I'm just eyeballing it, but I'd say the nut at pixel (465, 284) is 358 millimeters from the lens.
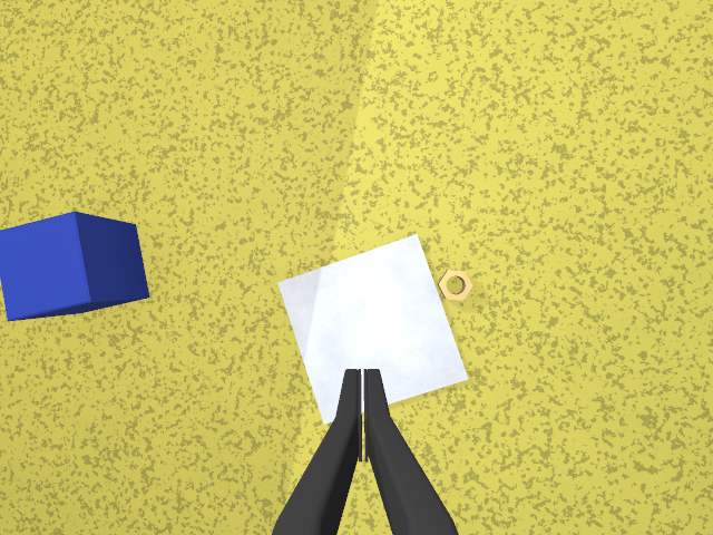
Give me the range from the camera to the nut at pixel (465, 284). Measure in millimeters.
245
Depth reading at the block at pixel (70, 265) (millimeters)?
223
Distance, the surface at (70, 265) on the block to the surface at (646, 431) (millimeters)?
373
